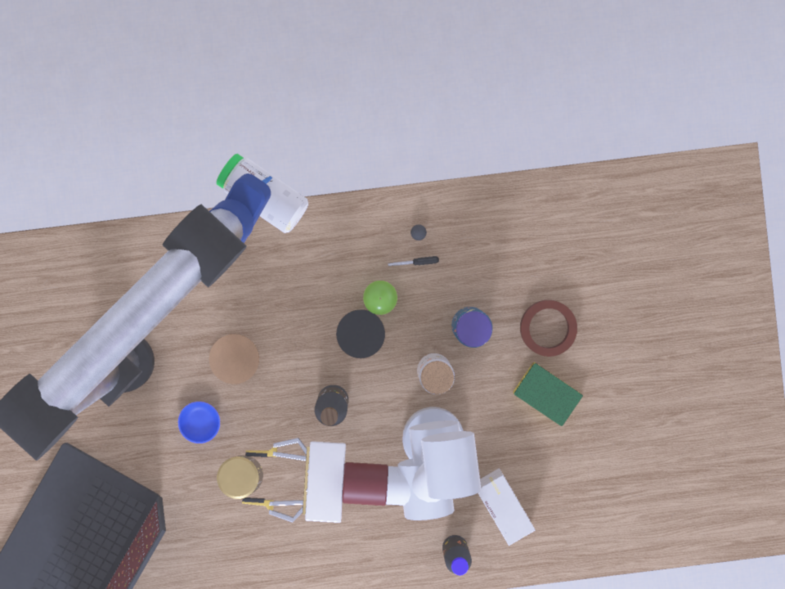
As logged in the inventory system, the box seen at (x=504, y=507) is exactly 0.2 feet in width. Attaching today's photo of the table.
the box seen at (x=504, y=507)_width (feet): 0.2
